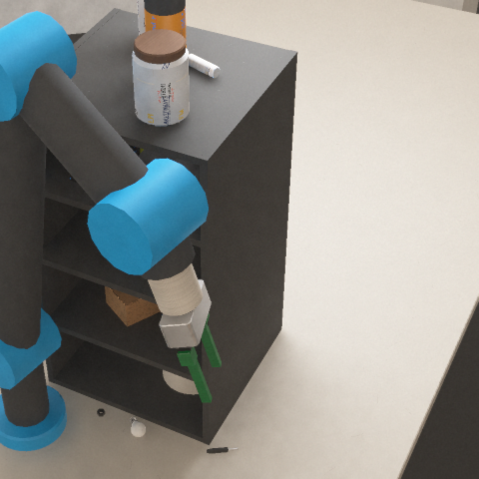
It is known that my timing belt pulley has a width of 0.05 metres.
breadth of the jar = 0.08 metres
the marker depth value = 1.63 metres
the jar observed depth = 1.48 metres
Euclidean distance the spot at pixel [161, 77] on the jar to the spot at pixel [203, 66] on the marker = 0.17 metres
